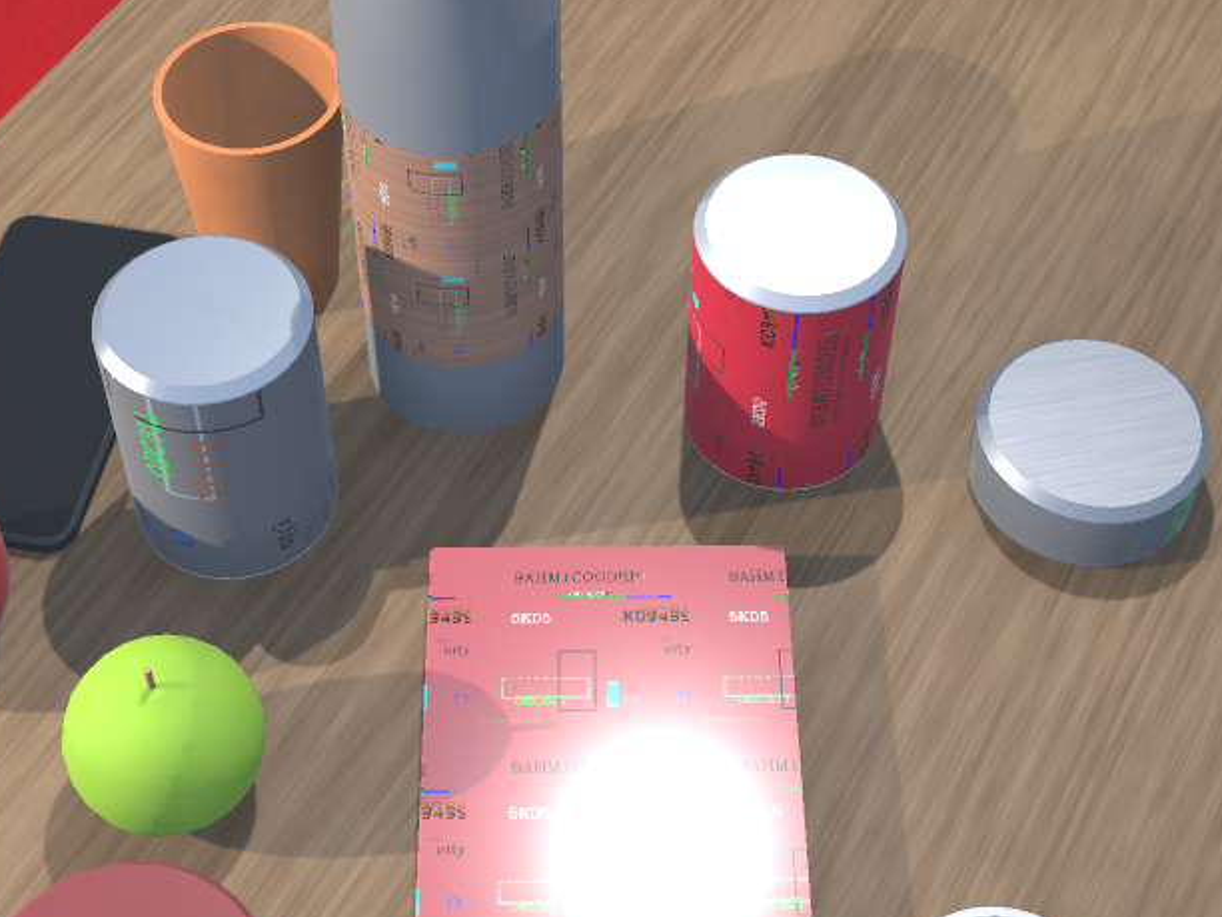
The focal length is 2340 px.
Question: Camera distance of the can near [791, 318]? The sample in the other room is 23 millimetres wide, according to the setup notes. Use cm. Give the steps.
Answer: Real size ≈ 7.1 cm
Edge pixels: (690, 316), (892, 328)
Size in the image = √((892 − 690)² + (328 − 316)²) = 202 px
Depth = focal length × real size ÷ size in the image = 2340 × 7.1 ÷ 202 = 82.2 cm
